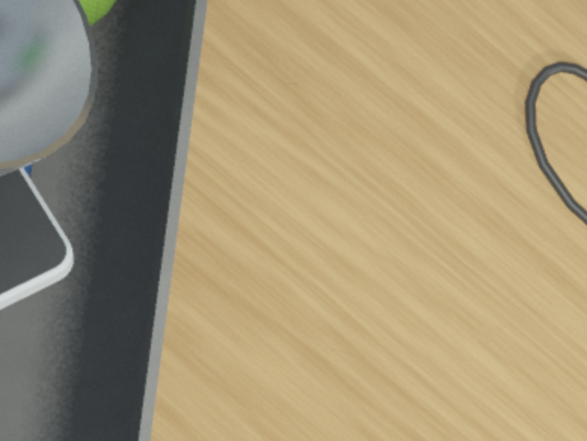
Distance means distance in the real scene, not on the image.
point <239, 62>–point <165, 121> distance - 0.04 metres
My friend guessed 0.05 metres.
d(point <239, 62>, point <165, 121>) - 0.04 metres
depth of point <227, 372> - 1.32 metres
